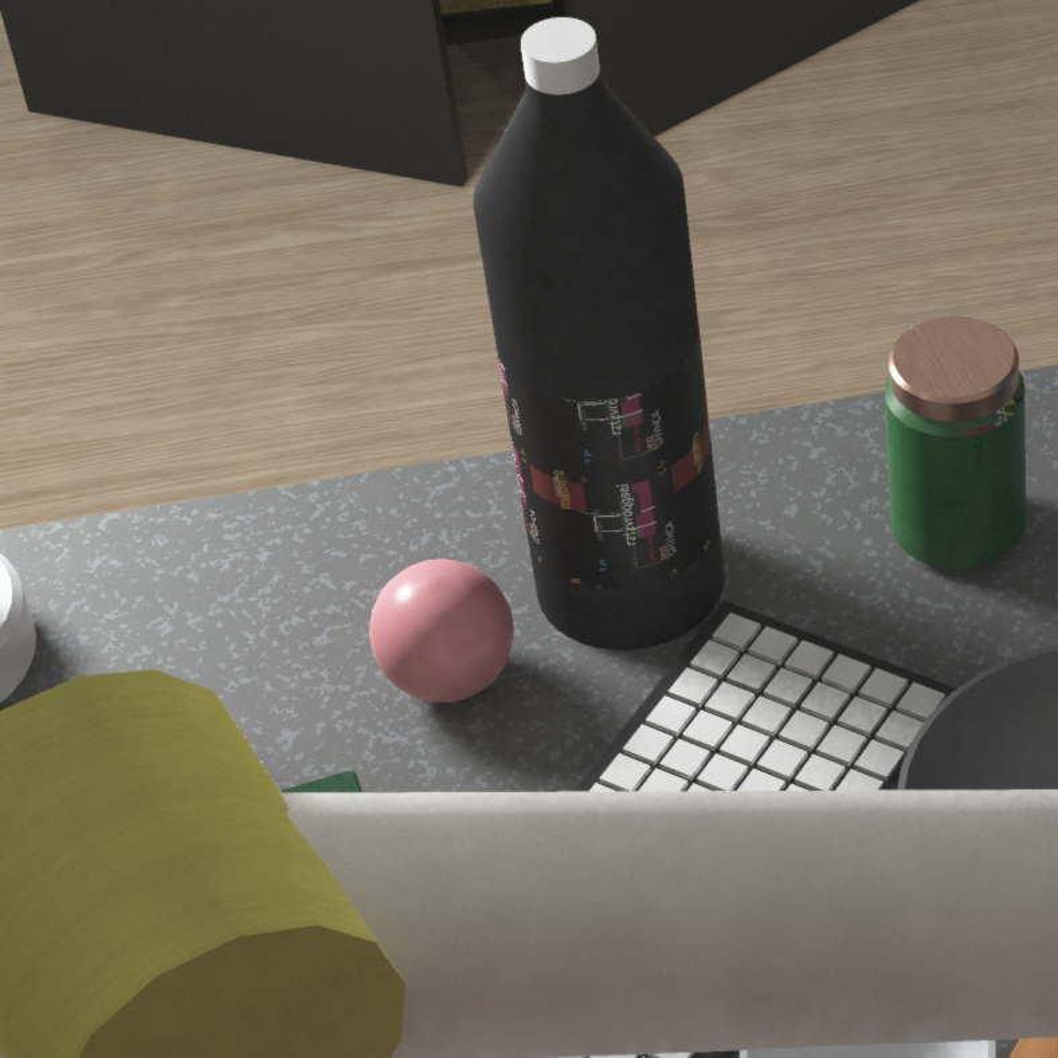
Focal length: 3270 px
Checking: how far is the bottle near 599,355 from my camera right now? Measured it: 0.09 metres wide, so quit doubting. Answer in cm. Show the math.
Real size ≈ 9.0 cm (given)
Endpoints: (495, 344), (697, 322)
Size in pixels = √((697 − 495)² + (344 − 322)²) = 203 px
Depth = focal length × real size ÷ size in pixels = 3270 × 9.0 ÷ 203 = 145.0 cm
